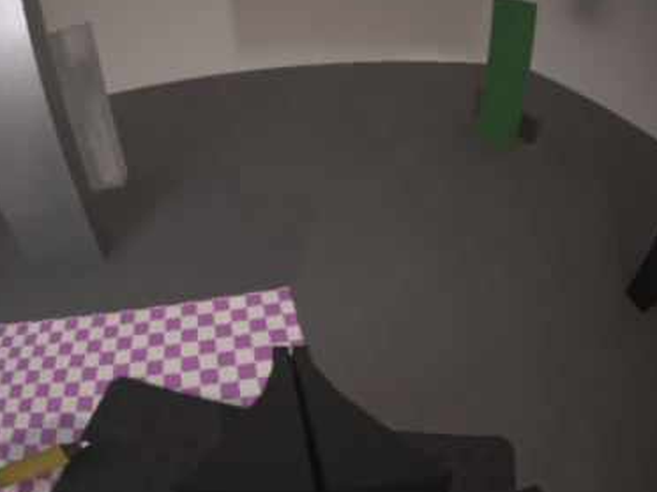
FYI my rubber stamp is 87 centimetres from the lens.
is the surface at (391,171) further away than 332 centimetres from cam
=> nope
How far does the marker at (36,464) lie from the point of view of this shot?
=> about 22 centimetres
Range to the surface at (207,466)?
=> about 7 centimetres
